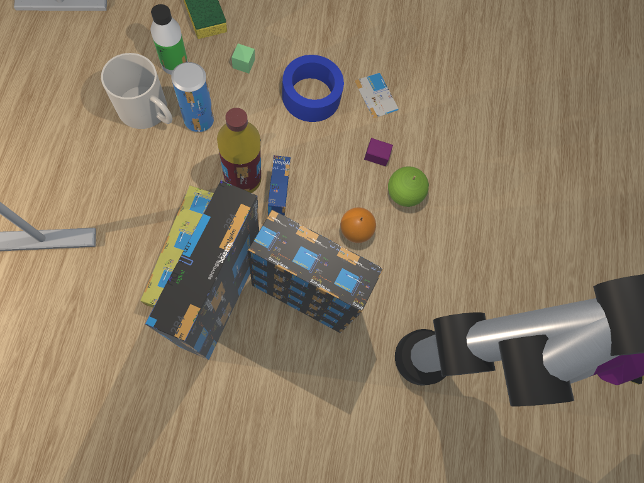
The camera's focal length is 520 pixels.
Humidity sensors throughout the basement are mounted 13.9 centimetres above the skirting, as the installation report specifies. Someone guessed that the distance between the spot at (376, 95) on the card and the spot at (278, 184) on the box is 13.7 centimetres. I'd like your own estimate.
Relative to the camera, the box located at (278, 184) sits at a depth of 84.1 centimetres.
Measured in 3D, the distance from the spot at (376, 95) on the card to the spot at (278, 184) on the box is 29.1 centimetres.
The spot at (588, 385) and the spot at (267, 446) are 53.1 centimetres apart.
